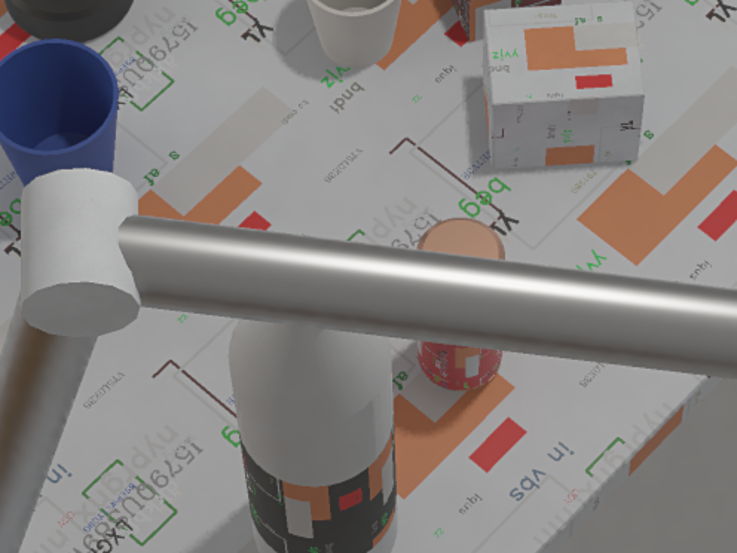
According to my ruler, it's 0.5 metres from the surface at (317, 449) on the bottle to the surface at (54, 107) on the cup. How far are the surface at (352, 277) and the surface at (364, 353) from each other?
about 0.3 metres
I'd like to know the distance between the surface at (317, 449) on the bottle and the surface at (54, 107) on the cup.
0.5 metres
